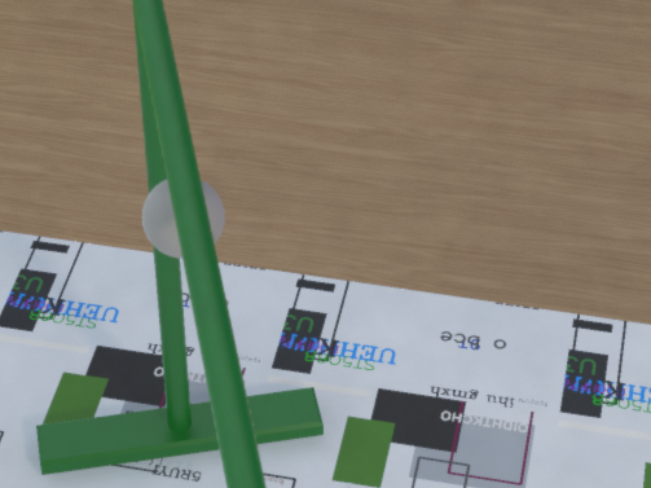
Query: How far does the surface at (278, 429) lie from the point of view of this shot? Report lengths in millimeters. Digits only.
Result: 1050
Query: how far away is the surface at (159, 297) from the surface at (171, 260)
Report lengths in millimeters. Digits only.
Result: 29
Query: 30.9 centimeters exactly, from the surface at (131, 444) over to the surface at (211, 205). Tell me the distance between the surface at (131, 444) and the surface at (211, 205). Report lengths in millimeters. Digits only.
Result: 309
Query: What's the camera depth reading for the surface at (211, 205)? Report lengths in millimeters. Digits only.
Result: 766
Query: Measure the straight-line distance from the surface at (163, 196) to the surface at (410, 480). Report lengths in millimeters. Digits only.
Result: 334
